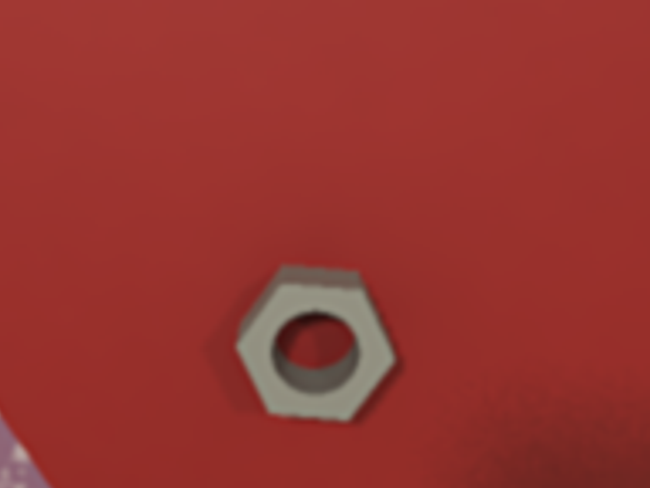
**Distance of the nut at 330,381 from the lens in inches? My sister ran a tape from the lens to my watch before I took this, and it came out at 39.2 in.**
11.6 in

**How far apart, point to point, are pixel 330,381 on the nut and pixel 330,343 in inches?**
0.6 in

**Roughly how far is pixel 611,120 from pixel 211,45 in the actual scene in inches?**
4.5 in

